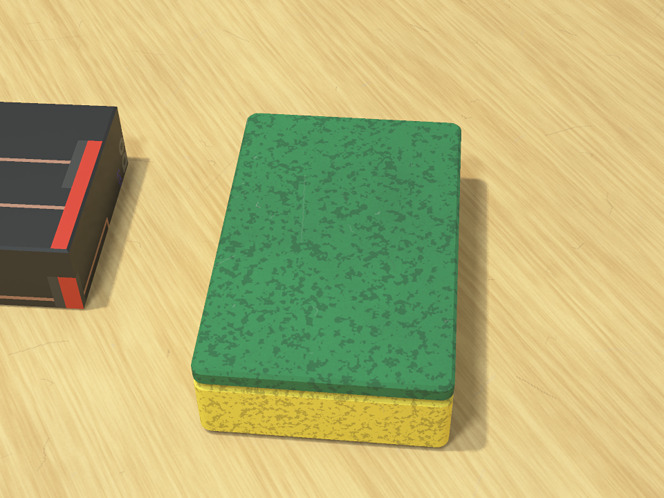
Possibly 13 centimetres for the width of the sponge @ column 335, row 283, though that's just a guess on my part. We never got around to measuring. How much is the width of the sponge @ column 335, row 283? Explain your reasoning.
Depth ≈ 31.7 cm
Endpoints: (213, 267), (457, 286)
Span in the image = √((457 - 213)² + (286 - 267)²) = 245 px
Focal length ≈ 1120 px
Real span = depth × span in the image / focal length = 31.7 × 245 / 1120 = 6.9 cm
